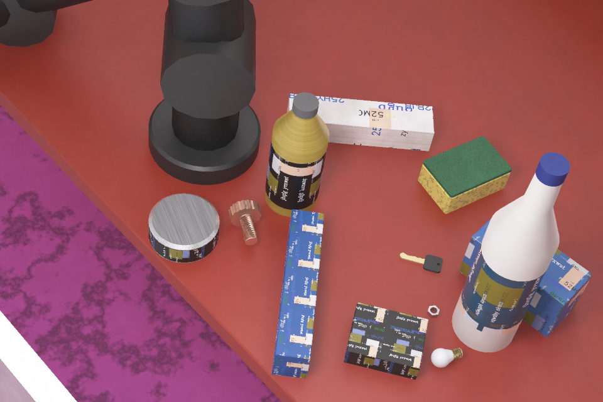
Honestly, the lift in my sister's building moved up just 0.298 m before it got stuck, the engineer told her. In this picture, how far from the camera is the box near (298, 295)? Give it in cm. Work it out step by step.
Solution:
True span ≈ 4.0 cm
Opposite edges: (281, 291), (316, 295)
Span in pixels = √((316 − 281)² + (295 − 291)²) = 35 px
Focal length ≈ 1120 px
Depth = focal length × true span ÷ span in pixels = 1120 × 4.0 ÷ 35 = 128.0 cm
